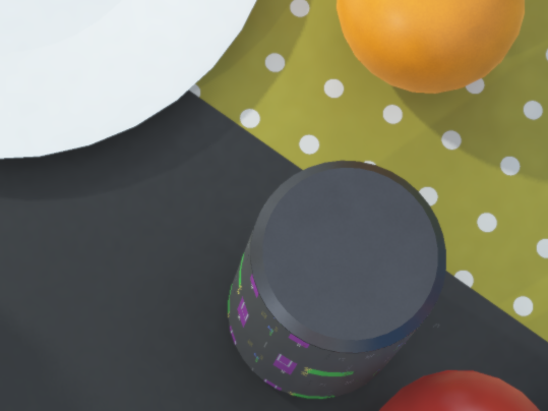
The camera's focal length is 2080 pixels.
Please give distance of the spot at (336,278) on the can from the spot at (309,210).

2.8 cm.

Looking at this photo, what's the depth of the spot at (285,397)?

86.7 cm.

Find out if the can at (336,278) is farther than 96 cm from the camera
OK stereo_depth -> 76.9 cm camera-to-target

No.

